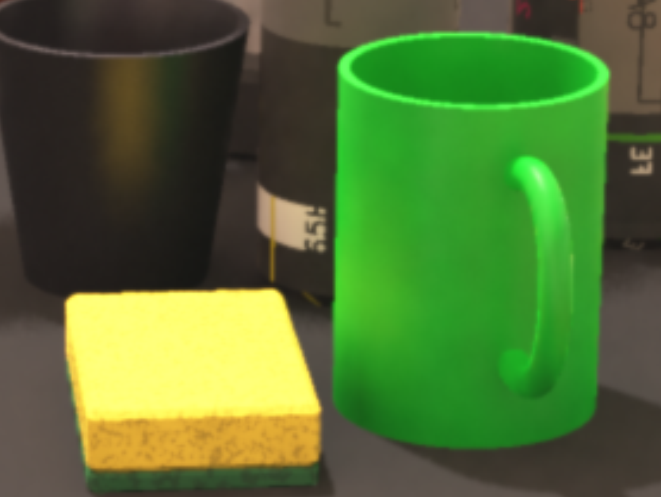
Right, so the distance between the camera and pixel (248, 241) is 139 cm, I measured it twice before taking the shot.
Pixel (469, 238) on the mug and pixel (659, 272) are 19.2 cm apart.
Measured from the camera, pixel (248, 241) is 139 cm away.
